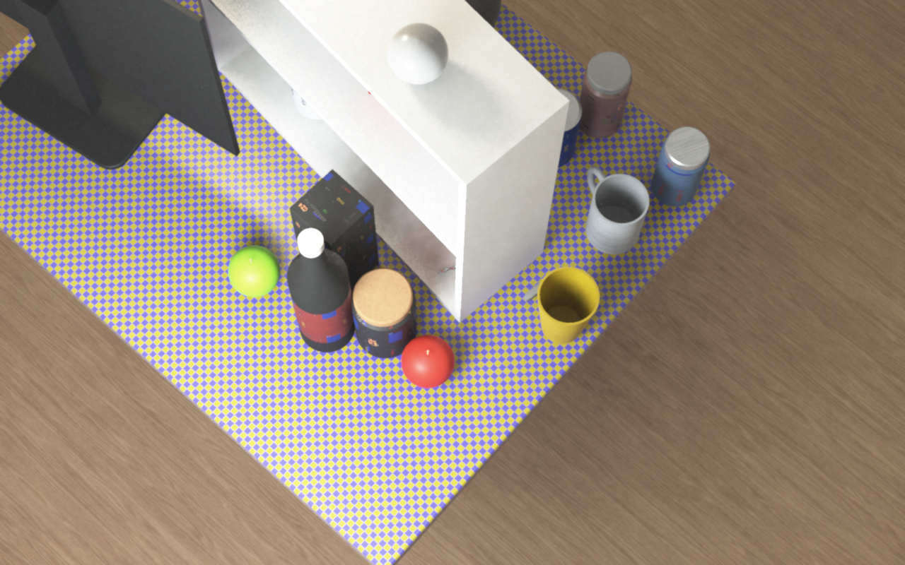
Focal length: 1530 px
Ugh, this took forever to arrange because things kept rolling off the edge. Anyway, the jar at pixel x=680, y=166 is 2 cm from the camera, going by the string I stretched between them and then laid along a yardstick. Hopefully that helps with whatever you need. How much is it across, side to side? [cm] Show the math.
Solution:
2 cm can't be right, so I'll go by the picture.
Depth ≈ 202.6 cm
Edge pixels: (658, 159), (703, 173)
Size in pixels = sqrt((703 - 658)^2 + (173 - 159)^2) = 47 px
Actual size = depth * size in pixels / focal length = 202.6 * 47 / 1530 = 6.2 cm
